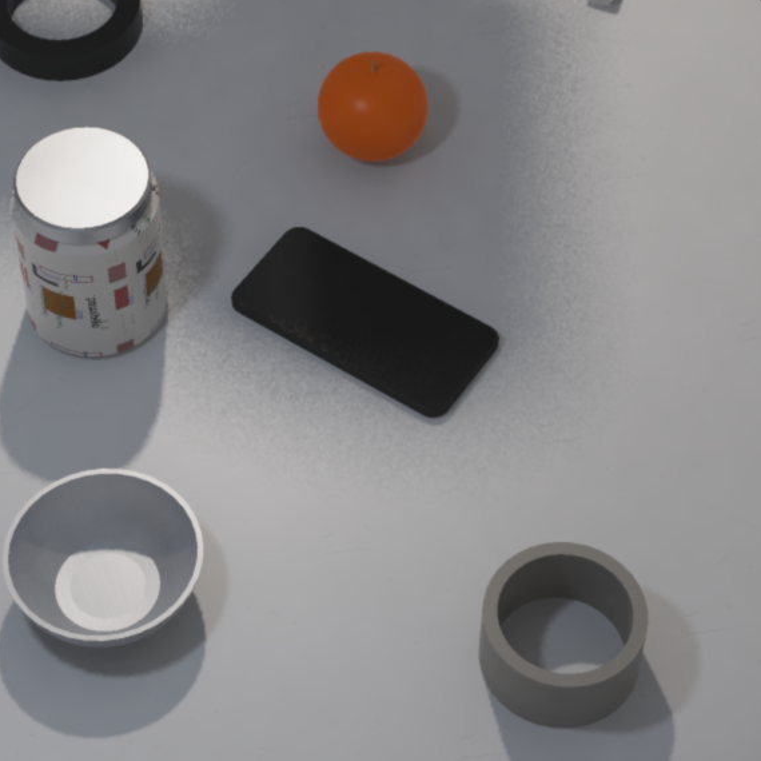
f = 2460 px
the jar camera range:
1.44 metres
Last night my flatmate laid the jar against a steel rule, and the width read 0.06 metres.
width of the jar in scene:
0.06 metres
